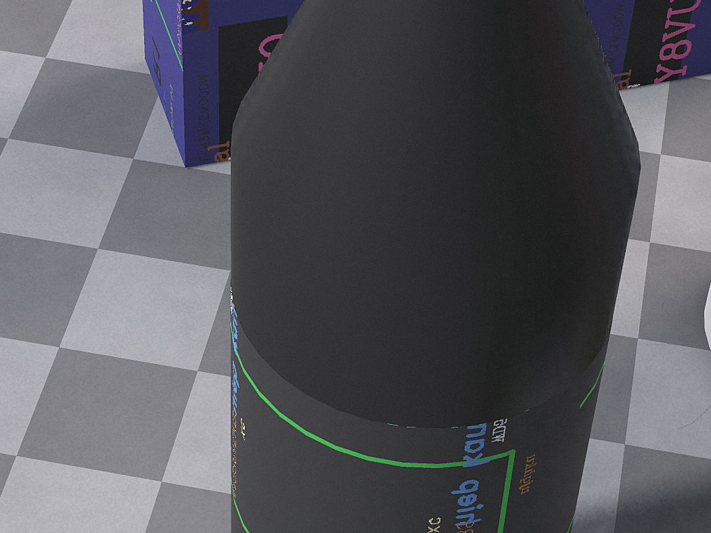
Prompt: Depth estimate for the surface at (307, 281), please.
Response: About 359 mm.

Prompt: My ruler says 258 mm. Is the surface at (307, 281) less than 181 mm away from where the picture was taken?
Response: Nope.

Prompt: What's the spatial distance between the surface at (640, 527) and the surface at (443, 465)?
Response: About 129 mm.

